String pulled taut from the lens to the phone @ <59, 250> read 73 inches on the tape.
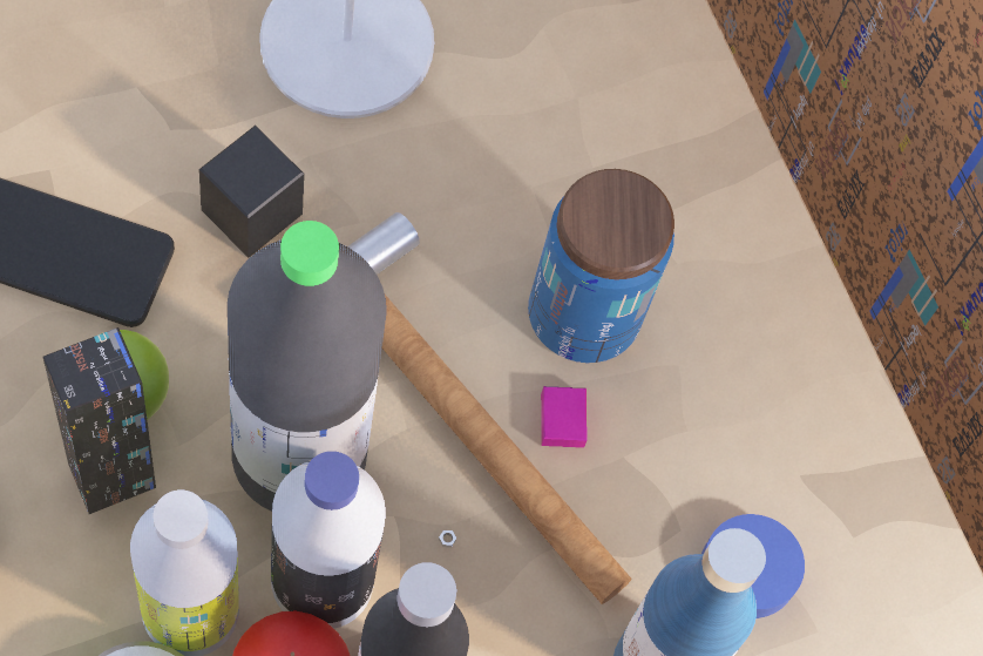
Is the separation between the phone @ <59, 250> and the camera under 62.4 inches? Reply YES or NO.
NO
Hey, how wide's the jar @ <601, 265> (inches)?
3.6
